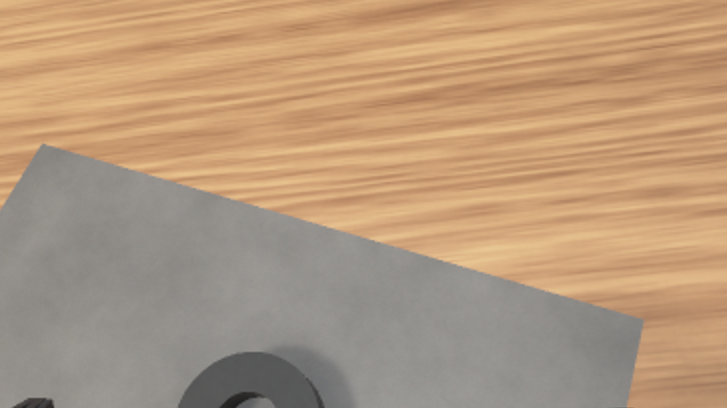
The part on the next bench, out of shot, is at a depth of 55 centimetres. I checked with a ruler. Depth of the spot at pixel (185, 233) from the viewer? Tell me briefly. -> Close to 33.7 centimetres.
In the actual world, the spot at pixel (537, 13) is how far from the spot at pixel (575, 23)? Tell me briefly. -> Just about 2.4 centimetres.
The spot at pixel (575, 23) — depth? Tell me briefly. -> Estimated at 37.5 centimetres.
